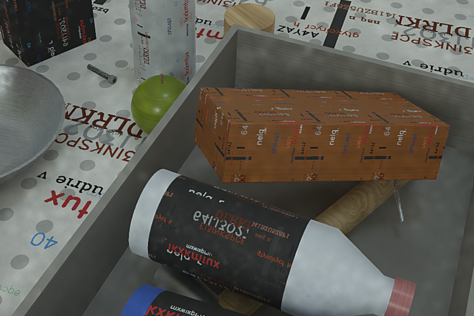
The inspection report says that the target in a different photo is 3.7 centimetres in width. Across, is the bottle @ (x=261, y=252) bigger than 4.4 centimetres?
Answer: Yes
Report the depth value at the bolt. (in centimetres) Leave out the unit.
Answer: 68.9
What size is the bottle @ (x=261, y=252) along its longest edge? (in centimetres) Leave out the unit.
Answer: 19.1
